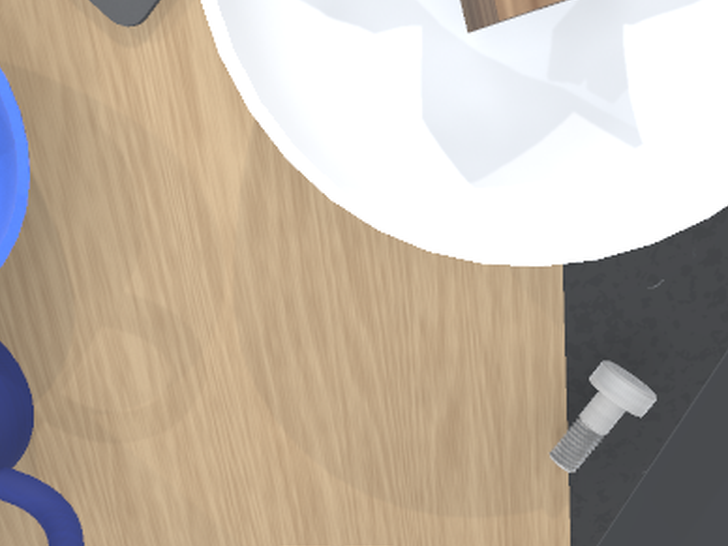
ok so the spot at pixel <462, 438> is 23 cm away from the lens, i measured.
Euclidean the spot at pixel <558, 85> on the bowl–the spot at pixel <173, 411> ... 15 cm
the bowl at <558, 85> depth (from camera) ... 20 cm
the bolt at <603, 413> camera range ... 21 cm
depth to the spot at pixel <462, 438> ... 23 cm
